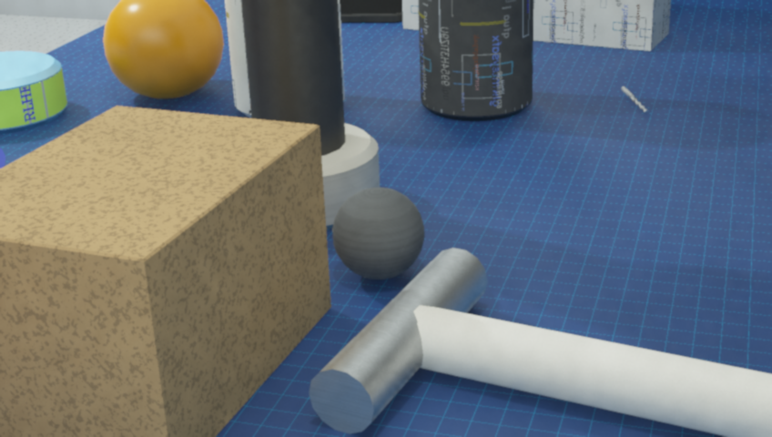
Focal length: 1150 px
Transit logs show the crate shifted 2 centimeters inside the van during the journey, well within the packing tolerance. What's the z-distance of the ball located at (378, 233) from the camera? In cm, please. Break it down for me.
Actual span ≈ 4.1 cm
Edge pixels: (332, 233), (423, 233)
Apparent span = 423 - 332 = 91 px
Distance from the camera = focal length × actual span / apparent span = 1150 × 4.1 / 91 = 51.8 cm
